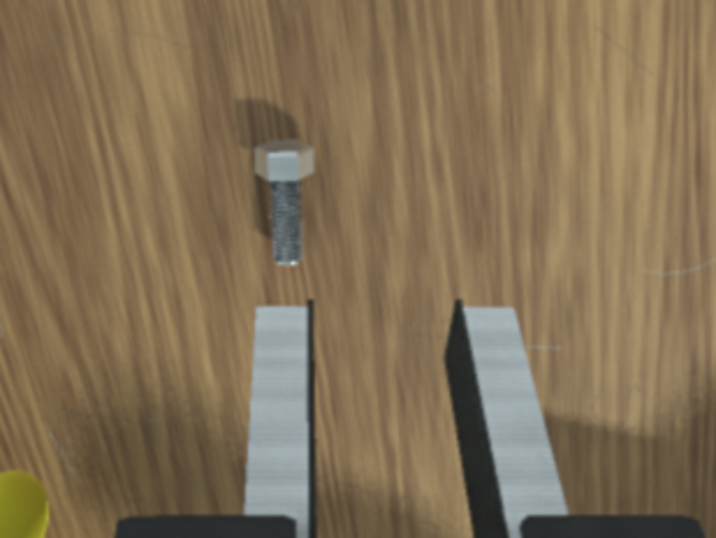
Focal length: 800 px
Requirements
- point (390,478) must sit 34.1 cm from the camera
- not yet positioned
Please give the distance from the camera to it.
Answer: 18.2 cm.
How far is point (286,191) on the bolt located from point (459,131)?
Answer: 3.4 cm.
